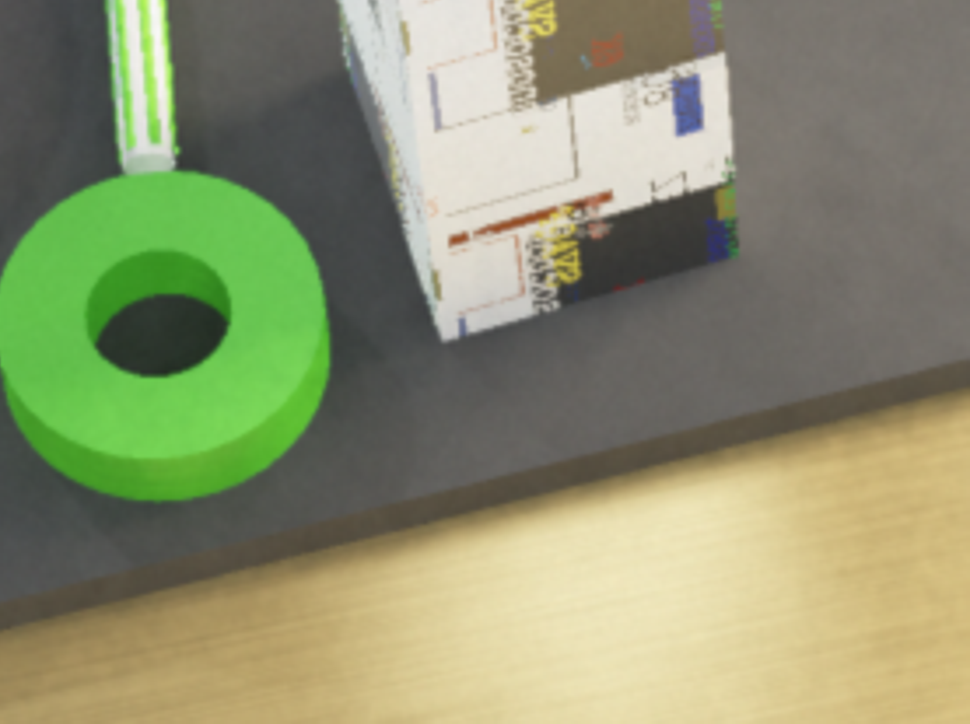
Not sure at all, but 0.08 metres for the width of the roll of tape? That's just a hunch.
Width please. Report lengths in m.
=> 0.07
